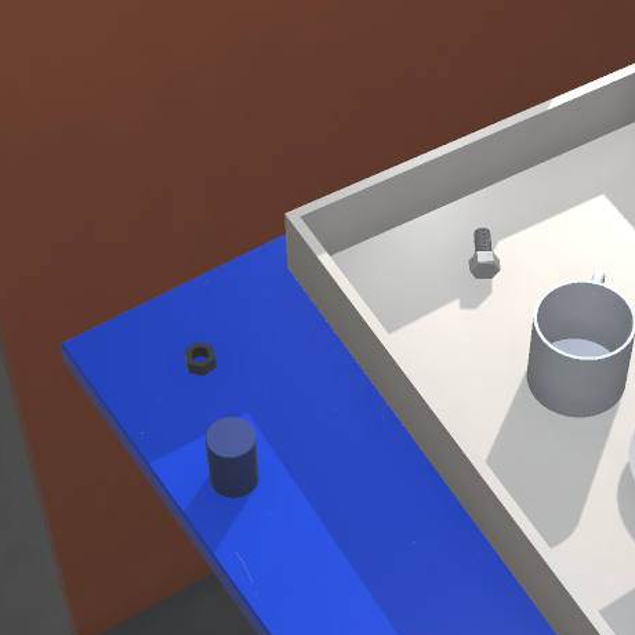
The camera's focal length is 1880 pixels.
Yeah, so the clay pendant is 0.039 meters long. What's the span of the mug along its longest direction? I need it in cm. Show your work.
Distance ≈ 164.2 cm
Endpoints: (573, 415), (589, 281)
Apparent size = sqrt((589 - 573)^2 + (415 - 281)^2) = 135 px
Actual size = distance * apparent size / focal length = 164.2 * 135 / 1880 = 11.8 cm
